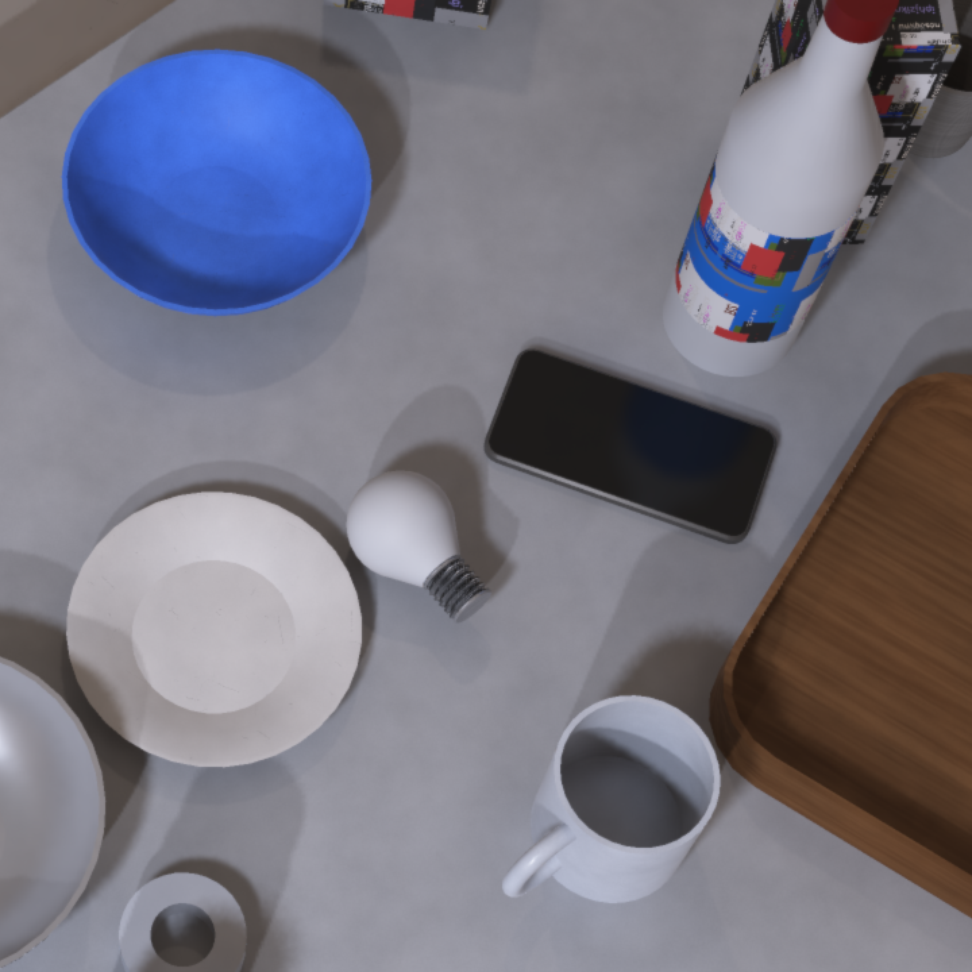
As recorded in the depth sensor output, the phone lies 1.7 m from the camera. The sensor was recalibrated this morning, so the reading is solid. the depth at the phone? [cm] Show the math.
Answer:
Depth = 170.0 cm (given)
So the depth is 170.0 cm.
